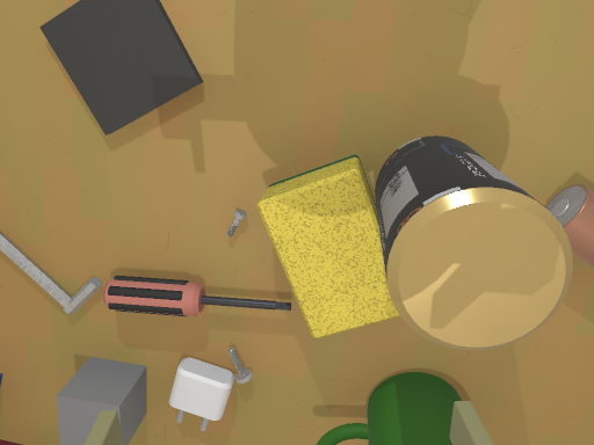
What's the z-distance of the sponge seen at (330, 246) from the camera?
263mm.

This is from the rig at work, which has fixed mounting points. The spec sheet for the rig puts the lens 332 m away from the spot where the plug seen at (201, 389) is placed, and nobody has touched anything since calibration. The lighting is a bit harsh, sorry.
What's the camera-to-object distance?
That 332 m doesn't fit this picture. I'd estimate 332mm.

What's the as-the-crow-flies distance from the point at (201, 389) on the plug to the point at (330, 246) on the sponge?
151mm.

